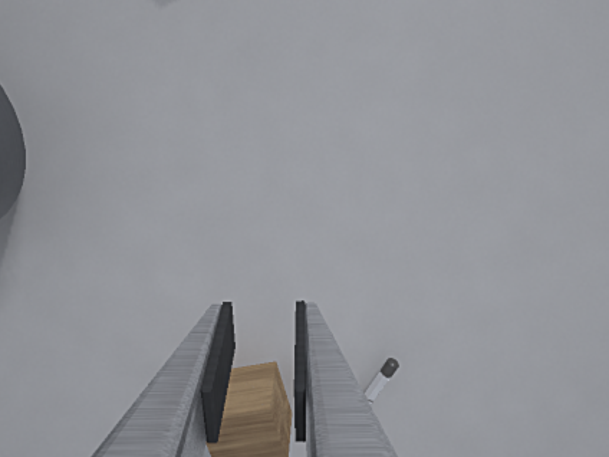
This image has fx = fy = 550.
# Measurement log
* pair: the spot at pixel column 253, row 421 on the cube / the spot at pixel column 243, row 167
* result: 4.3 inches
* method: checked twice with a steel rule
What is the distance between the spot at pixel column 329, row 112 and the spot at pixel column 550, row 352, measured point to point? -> 6 inches
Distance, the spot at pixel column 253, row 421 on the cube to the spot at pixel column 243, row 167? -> 4.3 inches
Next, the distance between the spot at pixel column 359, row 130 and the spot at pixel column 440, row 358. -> 4.6 inches
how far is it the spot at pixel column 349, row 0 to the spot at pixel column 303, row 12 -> 0.7 inches
